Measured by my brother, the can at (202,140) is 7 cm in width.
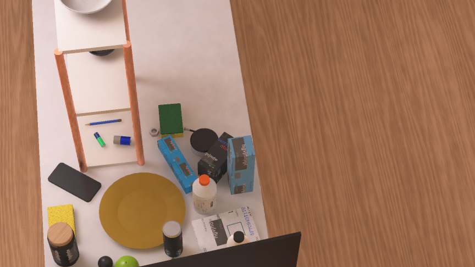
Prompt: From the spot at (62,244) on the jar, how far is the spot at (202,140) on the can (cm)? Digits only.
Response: 44

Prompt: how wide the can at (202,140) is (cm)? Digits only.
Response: 7

